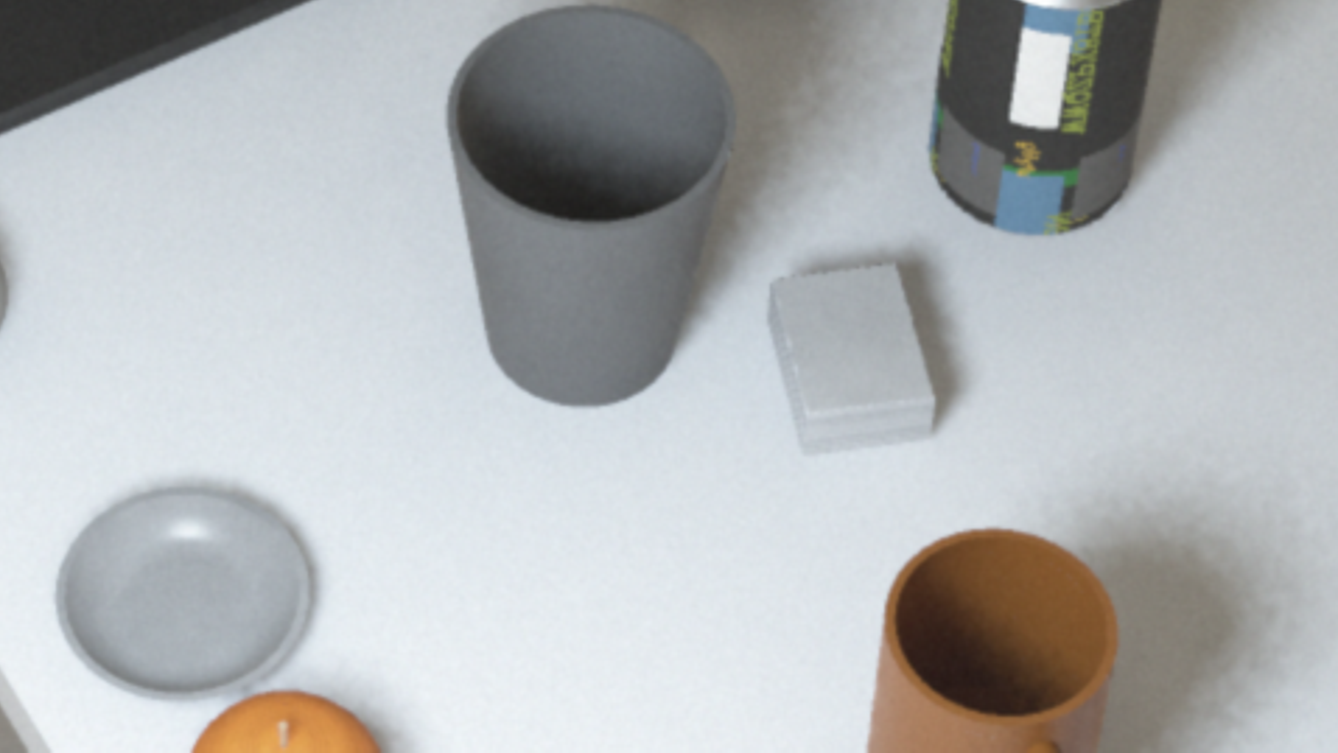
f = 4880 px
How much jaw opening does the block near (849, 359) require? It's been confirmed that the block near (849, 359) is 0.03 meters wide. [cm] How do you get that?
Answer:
True size ≈ 3.0 cm, as given
Answer: 3.0 cm
